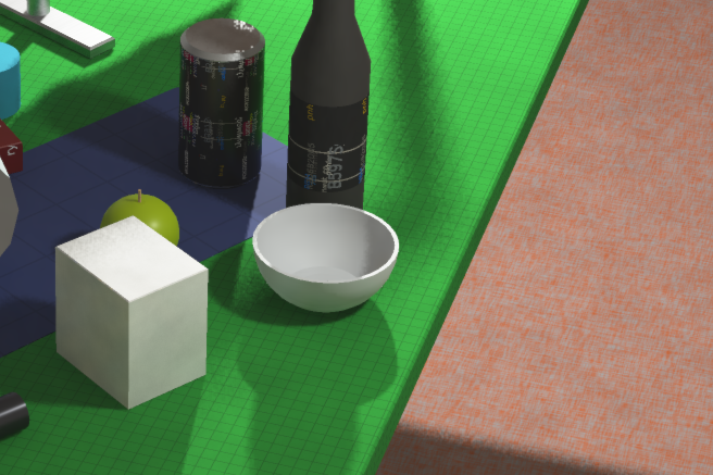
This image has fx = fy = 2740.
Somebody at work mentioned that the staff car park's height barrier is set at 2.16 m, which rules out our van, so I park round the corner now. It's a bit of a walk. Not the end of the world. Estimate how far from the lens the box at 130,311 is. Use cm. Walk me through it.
Actual span ≈ 11.0 cm
Edges: (55, 312), (207, 312)
Span in the image = 207 - 55 = 152 px
Depth = focal length * actual span / span in the image = 2740 * 11.0 / 152 = 198.3 cm
